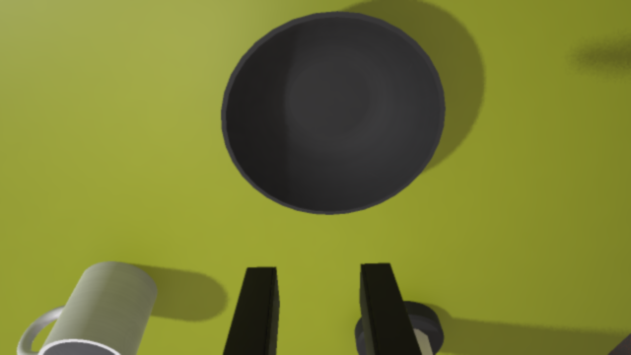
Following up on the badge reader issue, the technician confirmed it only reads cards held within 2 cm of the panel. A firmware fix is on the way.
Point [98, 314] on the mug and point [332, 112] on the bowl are 24.3 cm apart.
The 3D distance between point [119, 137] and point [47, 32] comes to 8.1 cm.
